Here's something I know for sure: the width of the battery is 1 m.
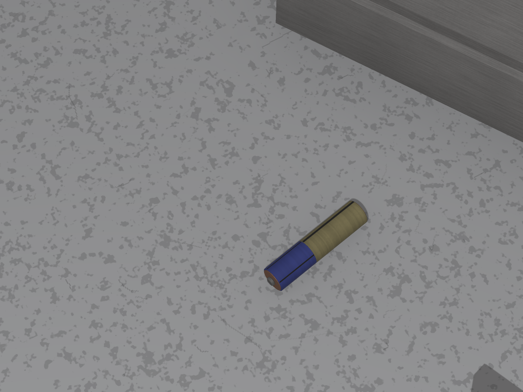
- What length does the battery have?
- 4.6 centimetres
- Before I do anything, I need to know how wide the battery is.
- It looks closer to 1 centimetre, so I'd double-check that 1 m.
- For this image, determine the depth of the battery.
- 54.4 centimetres
